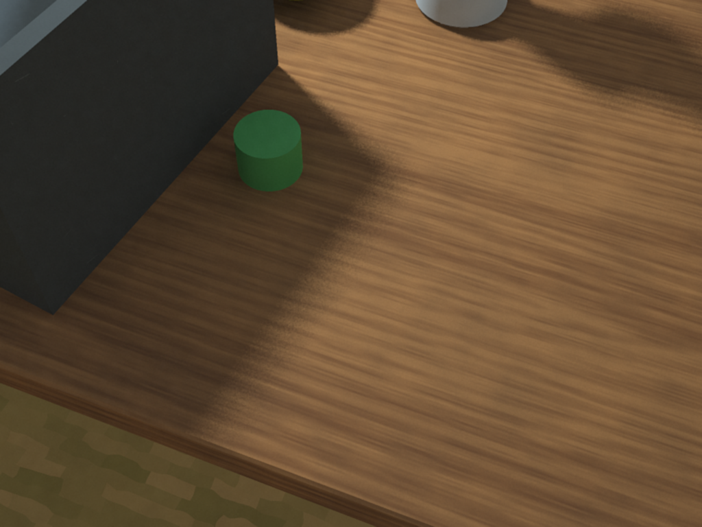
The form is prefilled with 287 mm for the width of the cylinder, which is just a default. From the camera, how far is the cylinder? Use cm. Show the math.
True span: about 4.3 cm
Edges: (236, 152), (301, 148)
Span in pixels = sqrt((301 - 236)^2 + (152 - 148)^2) = 65 px
Focal length: about 900 px
Distance = focal length * true span / span in pixels = 900 * 4.3 / 65 = 59.5 cm
